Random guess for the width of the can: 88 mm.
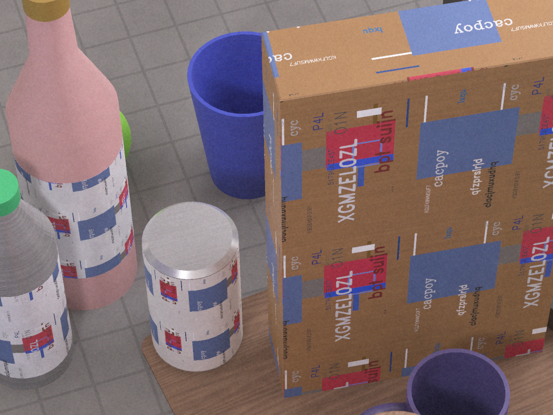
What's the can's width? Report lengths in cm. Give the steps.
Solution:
Distance ~ 131.0 cm
Edges: (146, 288), (240, 284)
Apparent size = sqrt((240 - 146)**2 + (288 - 284)**2) = 94 px
Focal length ~ 1900 px
Actual size = distance * apparent size / focal length = 131.0 * 94 / 1900 = 6.5 cm
